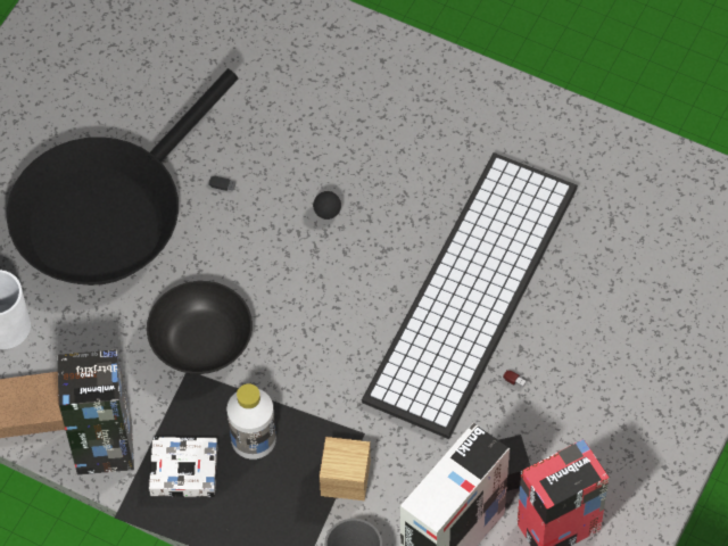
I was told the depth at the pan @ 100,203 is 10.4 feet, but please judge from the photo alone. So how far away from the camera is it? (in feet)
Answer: 11.7 feet
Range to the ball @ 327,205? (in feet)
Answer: 11.6 feet
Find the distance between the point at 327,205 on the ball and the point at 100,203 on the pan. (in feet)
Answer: 1.1 feet
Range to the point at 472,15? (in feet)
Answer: 14.9 feet
